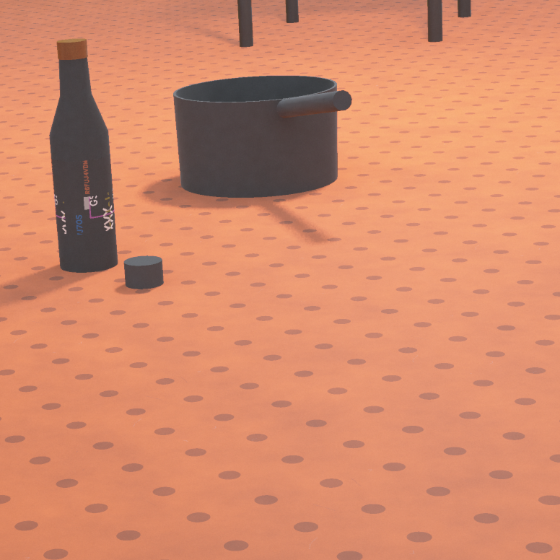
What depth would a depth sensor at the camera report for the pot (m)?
It's roughly 1.84 m from the lens.
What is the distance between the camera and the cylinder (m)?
Maybe 1.51 m.
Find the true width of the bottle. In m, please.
0.06 m, roughly.
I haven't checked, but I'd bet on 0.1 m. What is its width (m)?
0.06 m
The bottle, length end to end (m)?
Around 0.23 m, longest side.
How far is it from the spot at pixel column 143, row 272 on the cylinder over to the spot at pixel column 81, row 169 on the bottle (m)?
The distance is about 0.13 m.
